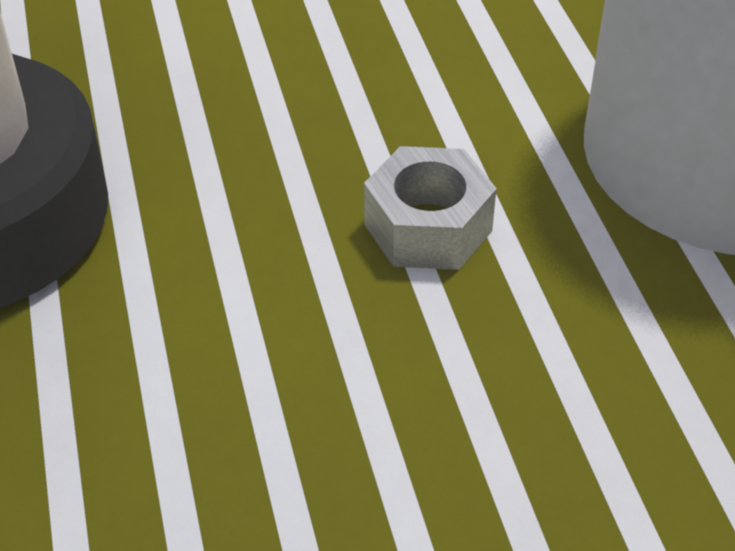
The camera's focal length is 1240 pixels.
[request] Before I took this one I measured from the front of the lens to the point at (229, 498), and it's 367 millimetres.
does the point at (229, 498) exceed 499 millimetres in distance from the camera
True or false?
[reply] false
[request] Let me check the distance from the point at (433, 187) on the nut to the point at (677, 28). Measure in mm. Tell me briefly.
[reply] 104 millimetres
